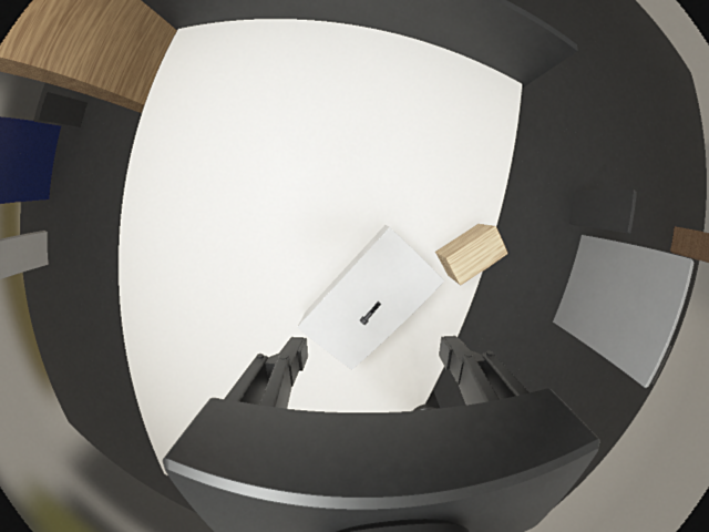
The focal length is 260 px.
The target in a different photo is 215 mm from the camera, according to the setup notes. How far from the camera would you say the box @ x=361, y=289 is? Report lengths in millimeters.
approx. 460 mm
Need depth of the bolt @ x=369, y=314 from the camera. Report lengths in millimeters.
approx. 456 mm
